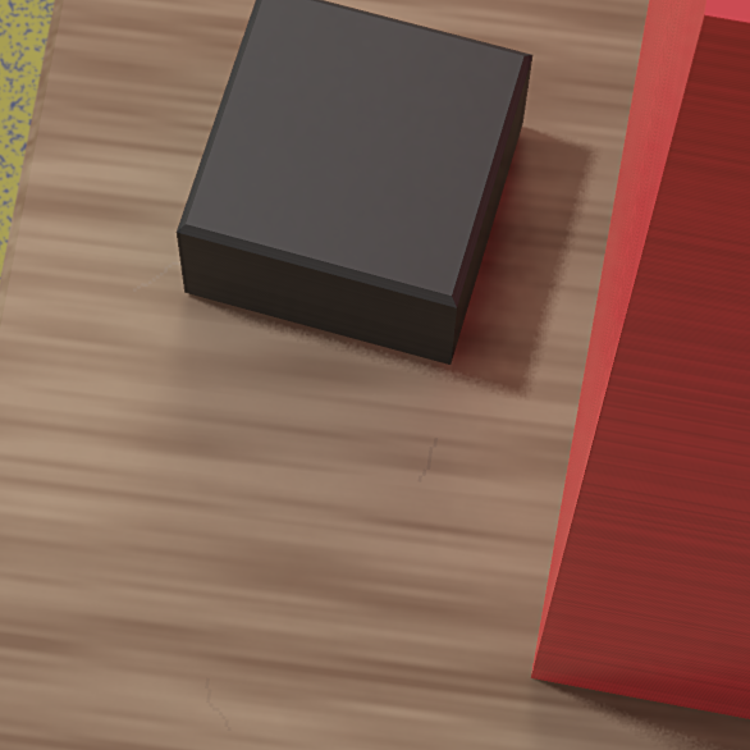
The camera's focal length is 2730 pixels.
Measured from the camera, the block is 43.6 cm away.
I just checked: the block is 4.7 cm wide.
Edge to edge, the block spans 4.7 cm.
